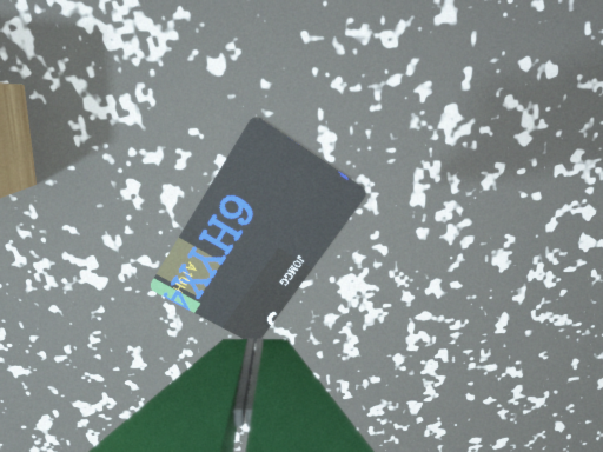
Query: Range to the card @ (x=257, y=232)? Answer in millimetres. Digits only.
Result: 163
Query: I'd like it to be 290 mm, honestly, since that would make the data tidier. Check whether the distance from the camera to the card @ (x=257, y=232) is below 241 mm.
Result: Yes
